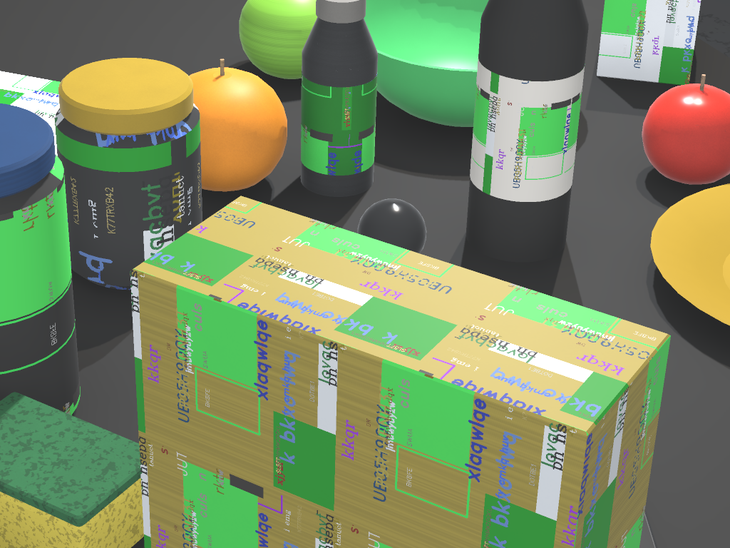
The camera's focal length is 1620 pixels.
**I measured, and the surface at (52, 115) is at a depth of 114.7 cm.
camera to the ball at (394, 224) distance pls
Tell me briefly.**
The camera is 101.7 cm from the ball at (394, 224).

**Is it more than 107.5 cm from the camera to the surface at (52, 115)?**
Yes

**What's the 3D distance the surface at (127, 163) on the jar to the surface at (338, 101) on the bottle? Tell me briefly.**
It comes to 18.5 cm.

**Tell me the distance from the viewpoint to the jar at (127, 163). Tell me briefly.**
That's 96 cm.

